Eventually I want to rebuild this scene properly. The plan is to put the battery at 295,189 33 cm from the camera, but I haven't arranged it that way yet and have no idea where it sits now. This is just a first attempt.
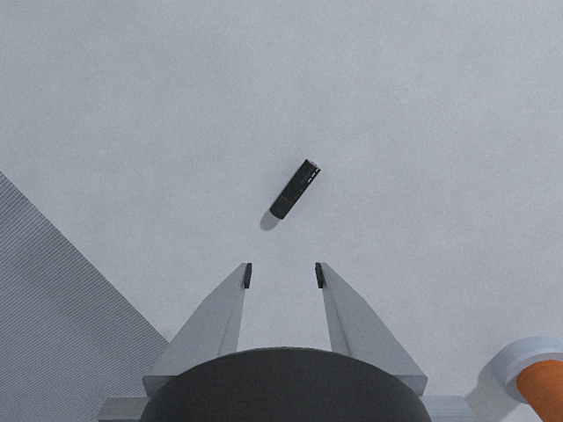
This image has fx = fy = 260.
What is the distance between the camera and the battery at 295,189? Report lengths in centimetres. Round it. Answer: 25 cm
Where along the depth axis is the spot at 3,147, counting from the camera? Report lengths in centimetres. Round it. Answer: 28 cm
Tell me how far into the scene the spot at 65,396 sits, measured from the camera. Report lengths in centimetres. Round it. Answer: 180 cm
